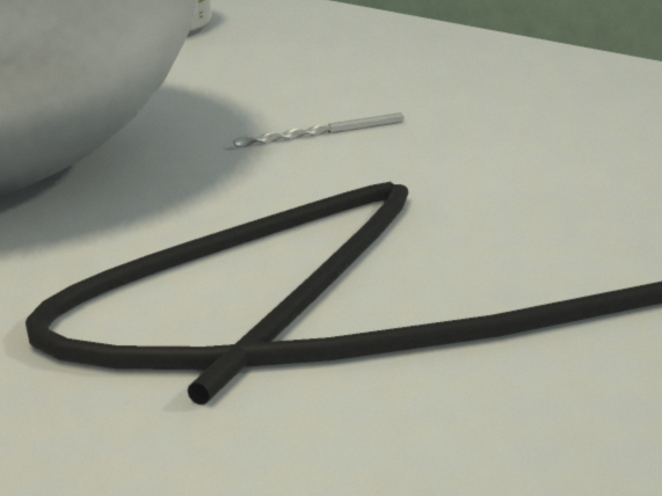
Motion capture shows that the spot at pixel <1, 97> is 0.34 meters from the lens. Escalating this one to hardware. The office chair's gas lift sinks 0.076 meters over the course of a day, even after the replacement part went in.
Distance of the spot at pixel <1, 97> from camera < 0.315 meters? no
